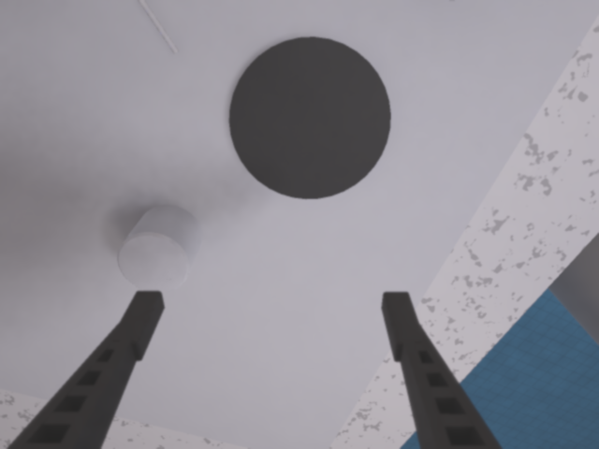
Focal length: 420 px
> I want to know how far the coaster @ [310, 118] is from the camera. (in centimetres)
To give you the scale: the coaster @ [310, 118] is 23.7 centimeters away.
23.7
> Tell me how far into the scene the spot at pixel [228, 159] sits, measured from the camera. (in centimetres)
25.2
